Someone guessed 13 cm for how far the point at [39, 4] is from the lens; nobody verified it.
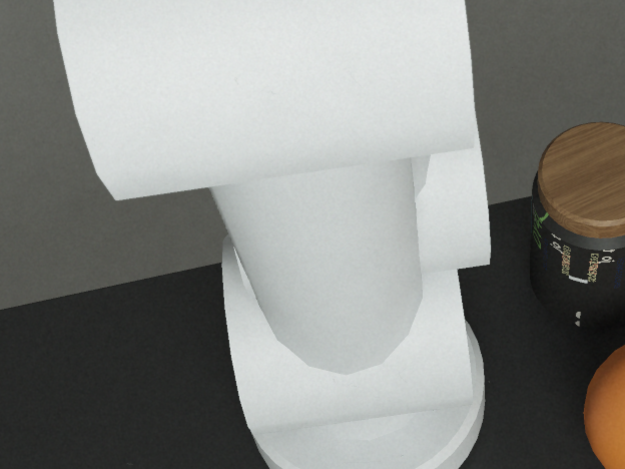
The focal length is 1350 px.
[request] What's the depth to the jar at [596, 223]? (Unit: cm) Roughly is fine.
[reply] It's 66 cm away.
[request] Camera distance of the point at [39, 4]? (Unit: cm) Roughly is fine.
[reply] Estimated at 193 cm.
